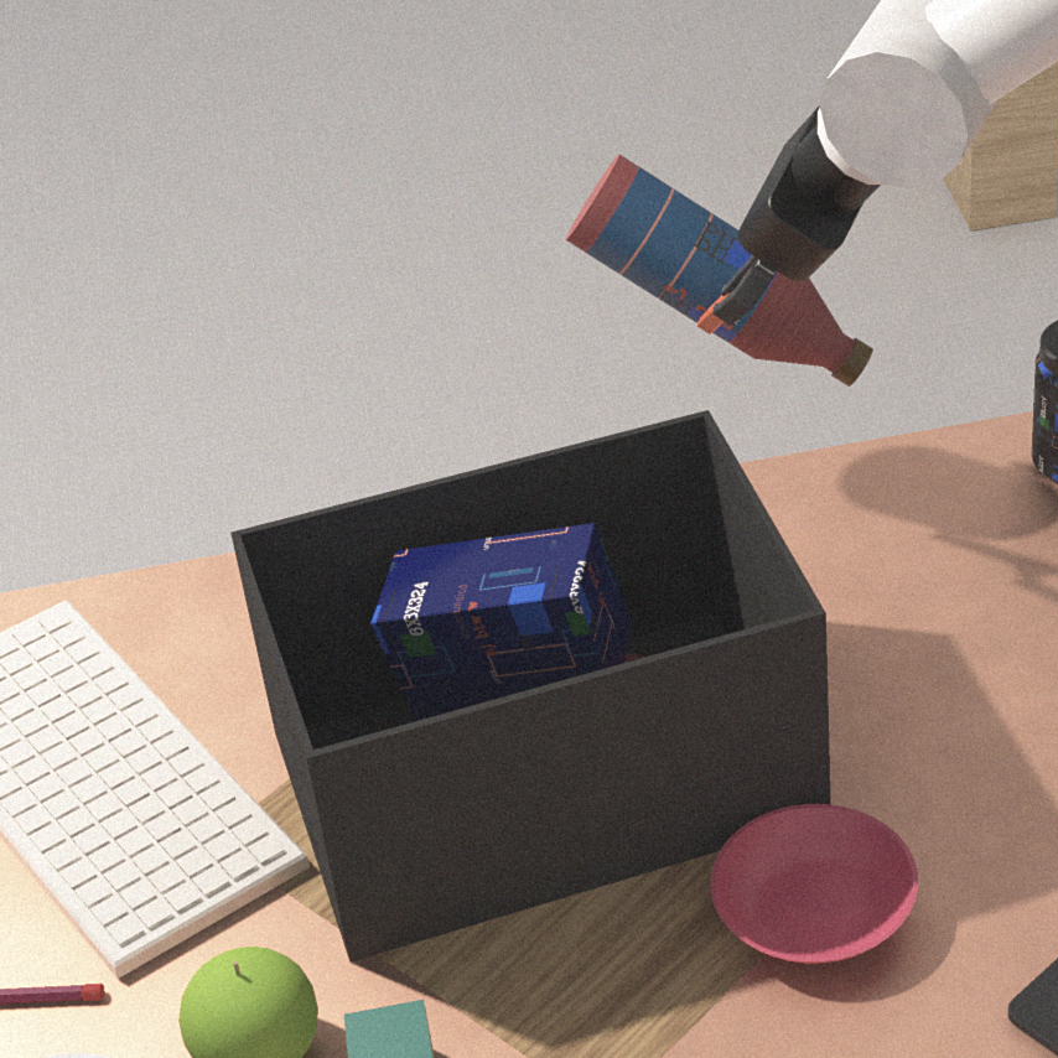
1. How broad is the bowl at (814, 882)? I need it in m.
0.12 m
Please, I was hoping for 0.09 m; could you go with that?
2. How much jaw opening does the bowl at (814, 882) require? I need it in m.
0.12 m
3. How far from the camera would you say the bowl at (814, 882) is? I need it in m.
1.56 m
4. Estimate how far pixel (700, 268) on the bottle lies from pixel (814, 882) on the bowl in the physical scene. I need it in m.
0.4 m
